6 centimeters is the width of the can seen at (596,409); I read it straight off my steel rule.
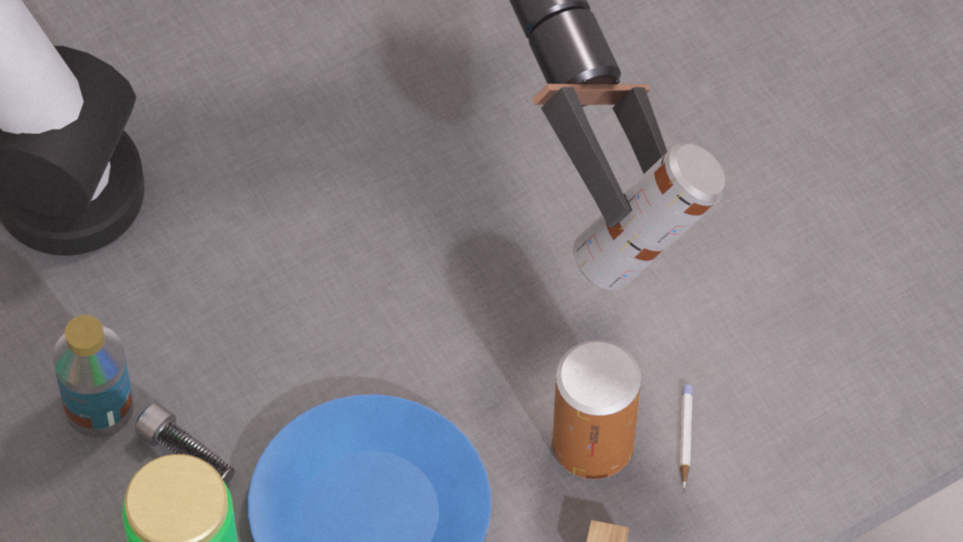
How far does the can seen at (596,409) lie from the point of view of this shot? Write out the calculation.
Actual size = 6.0 cm (given)
Endpoints: (554, 405), (637, 414)
Size in pixels = √((637 - 554)² + (414 - 405)²) = 83 px
Focal length ≈ 3360 px
Depth = focal length × actual size / size in pixels = 3360 × 6.0 / 83 = 242.9 cm
